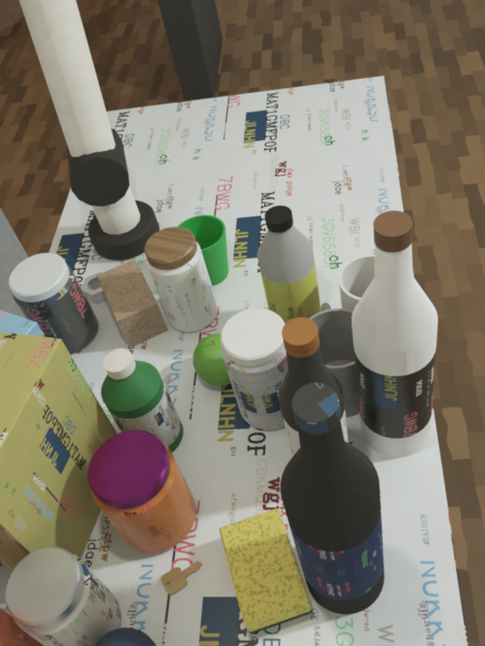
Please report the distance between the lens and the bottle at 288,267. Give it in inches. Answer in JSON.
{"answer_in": 30}
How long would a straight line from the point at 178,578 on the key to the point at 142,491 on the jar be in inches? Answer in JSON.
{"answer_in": 4.7}
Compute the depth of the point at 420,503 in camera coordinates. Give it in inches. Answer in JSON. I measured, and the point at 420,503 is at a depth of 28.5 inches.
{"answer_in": 28.5}
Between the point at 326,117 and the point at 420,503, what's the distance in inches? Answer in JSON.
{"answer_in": 28.8}
